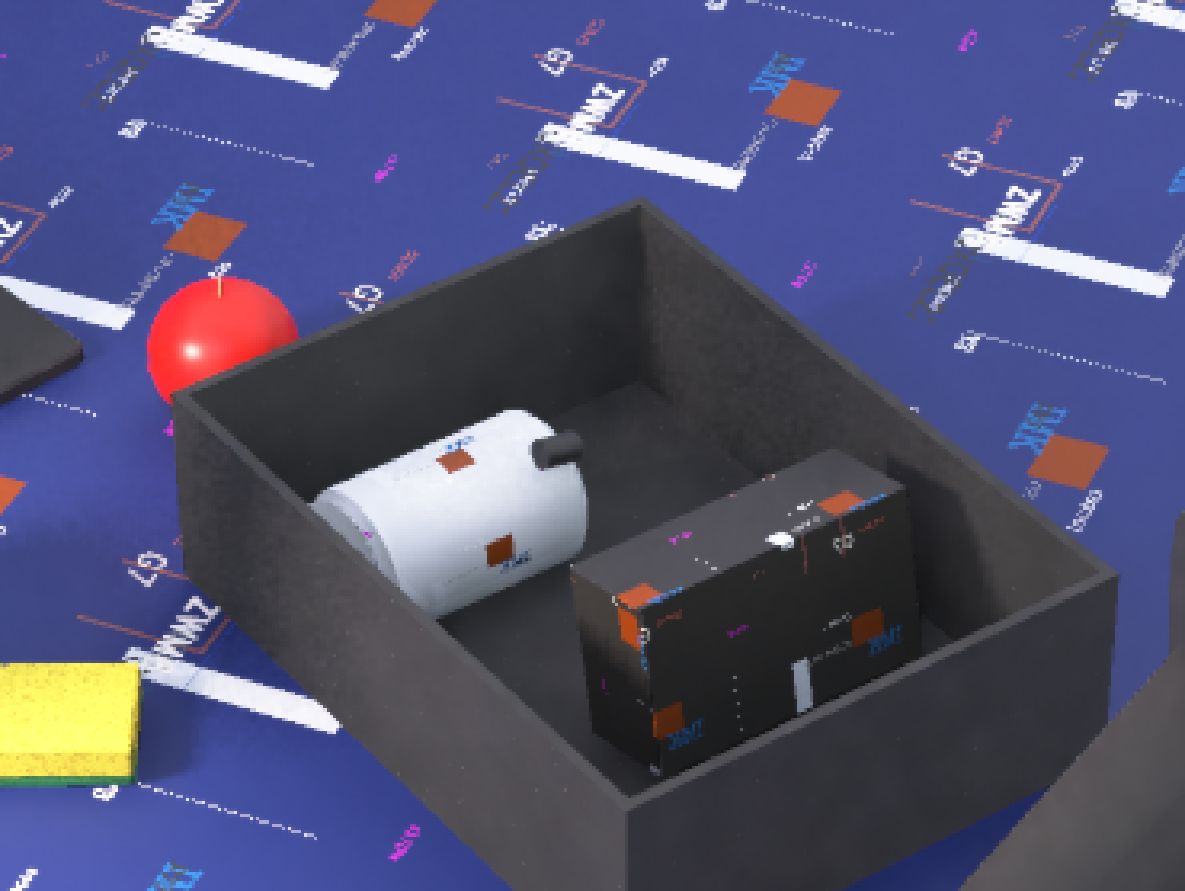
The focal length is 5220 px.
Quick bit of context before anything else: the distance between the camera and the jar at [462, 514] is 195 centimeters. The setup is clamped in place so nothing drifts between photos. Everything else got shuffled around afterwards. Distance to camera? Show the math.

Depth ~ 195.0 cm, as given
There's nothing to calculate: the depth is 195.0 cm.
